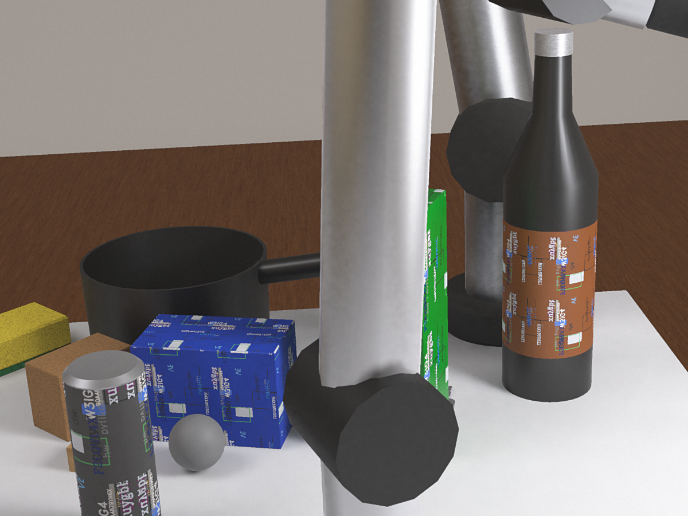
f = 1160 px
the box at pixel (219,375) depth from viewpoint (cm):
90
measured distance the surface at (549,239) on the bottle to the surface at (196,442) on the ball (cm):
32
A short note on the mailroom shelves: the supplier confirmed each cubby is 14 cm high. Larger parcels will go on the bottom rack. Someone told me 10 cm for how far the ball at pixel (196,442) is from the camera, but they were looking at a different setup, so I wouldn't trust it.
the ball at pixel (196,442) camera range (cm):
86
